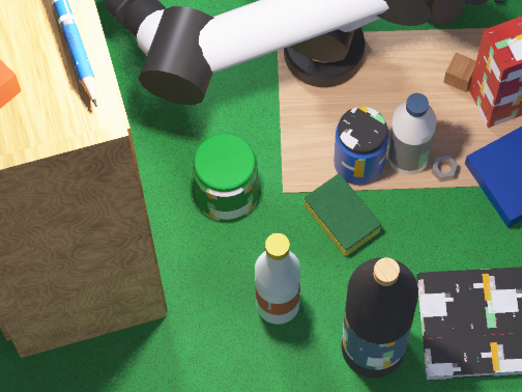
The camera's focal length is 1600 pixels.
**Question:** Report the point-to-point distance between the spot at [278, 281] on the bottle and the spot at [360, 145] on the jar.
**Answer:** 0.24 metres

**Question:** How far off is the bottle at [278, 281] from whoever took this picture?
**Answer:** 2.06 metres

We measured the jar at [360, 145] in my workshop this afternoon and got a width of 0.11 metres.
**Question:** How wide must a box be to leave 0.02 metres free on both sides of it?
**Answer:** 0.15 metres

